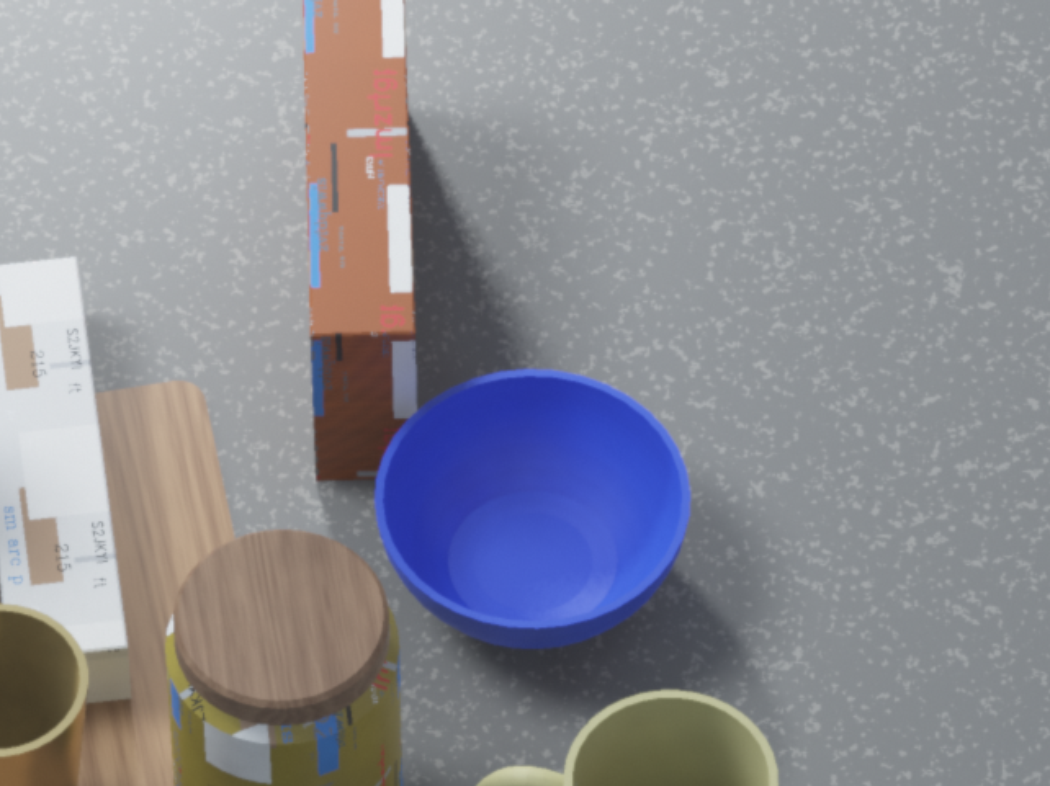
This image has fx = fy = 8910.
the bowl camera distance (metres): 3.34
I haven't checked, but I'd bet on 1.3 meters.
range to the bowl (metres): 3.34
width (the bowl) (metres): 0.12
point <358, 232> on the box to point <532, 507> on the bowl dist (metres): 0.13
